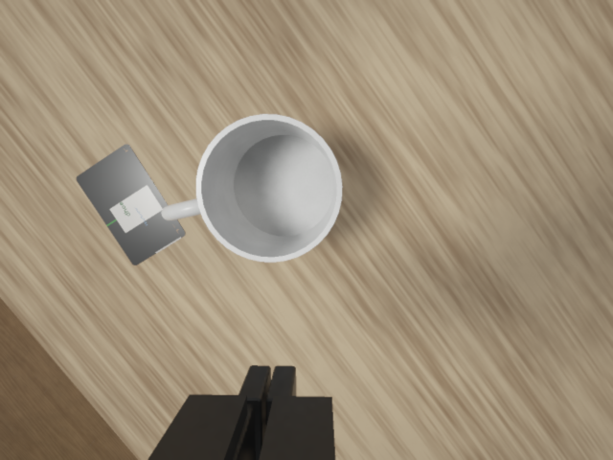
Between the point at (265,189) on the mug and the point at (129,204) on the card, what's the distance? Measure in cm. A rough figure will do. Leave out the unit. 11
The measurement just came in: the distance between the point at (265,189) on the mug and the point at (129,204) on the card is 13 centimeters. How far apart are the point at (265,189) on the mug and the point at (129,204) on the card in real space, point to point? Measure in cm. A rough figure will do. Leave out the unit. 13
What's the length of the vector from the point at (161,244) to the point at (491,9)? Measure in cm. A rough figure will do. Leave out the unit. 35
